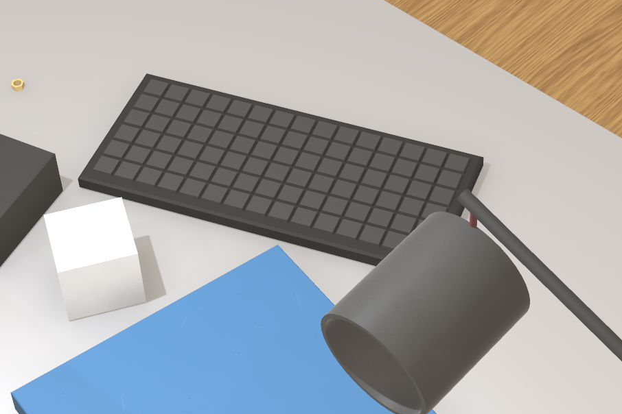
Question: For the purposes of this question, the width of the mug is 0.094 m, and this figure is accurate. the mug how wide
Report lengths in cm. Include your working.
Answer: Actual size = 9.4 cm, as given
So the width is 9.4 cm.
